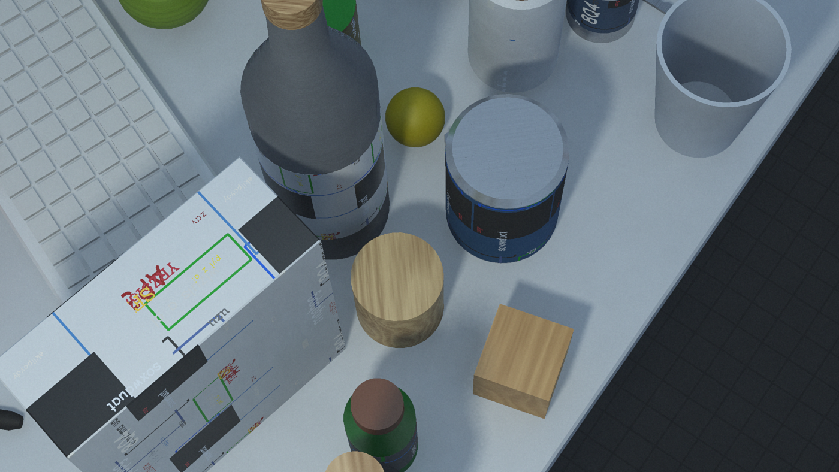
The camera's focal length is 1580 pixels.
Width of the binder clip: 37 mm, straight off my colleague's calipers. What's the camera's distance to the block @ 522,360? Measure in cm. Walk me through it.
Physical size ≈ 4.9 cm
Opposite edges: (483, 347), (559, 374)
Apparent size = sqrt((559 - 483)^2 + (374 - 347)^2) = 81 px
Depth = focal length * physical size / apparent size = 1580 * 4.9 / 81 = 95.6 cm
